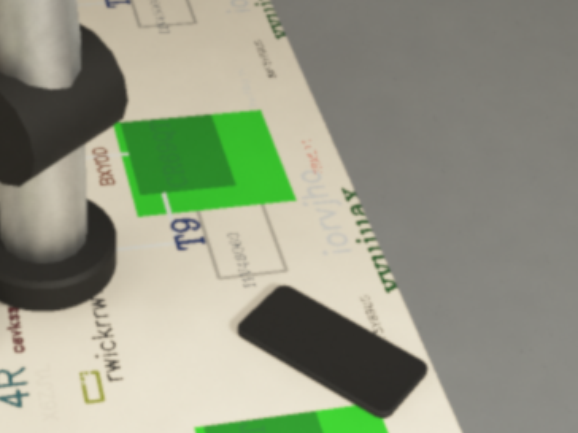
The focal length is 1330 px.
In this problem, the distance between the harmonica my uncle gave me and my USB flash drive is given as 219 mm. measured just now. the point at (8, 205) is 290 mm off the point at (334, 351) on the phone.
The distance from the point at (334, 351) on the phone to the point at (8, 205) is 290 mm.
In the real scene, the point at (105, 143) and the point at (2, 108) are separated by 305 mm, point to point.
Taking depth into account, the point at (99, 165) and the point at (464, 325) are 992 mm apart.
